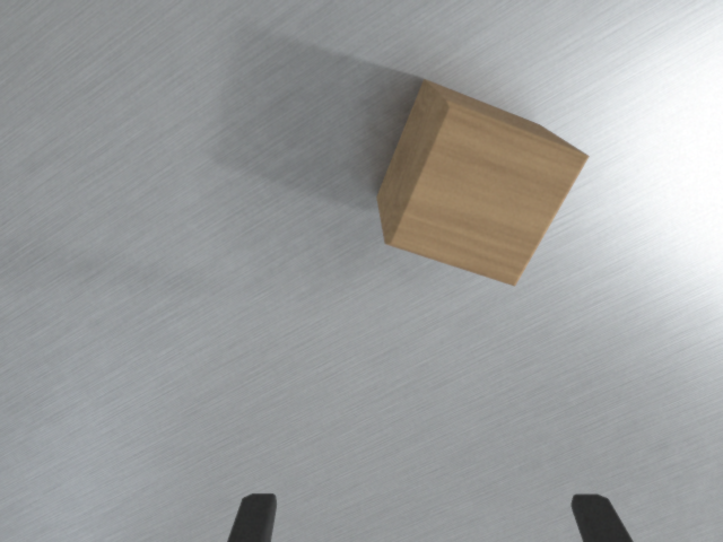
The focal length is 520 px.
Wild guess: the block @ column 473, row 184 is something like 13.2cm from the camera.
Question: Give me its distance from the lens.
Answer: The range from the camera to the block @ column 473, row 184 is 11.1cm.

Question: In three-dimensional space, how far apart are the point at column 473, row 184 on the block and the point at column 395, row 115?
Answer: The distance from the point at column 473, row 184 on the block to the point at column 395, row 115 is 3.7cm.

